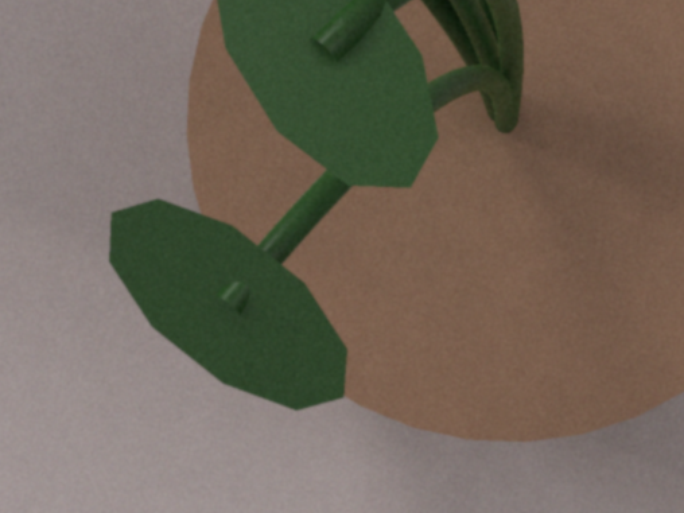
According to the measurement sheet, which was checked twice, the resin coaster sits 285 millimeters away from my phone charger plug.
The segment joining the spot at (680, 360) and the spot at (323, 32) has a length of 230 millimeters.
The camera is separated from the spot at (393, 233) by 530 millimeters.
